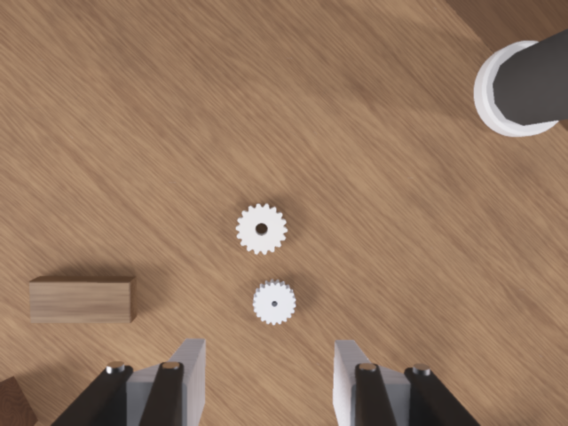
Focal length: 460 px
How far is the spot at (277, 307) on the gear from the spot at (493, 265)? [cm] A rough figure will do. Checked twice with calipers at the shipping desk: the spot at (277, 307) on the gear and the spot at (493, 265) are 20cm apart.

20cm

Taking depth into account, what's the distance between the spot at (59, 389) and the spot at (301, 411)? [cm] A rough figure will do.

22cm

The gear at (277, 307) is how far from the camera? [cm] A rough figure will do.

39cm

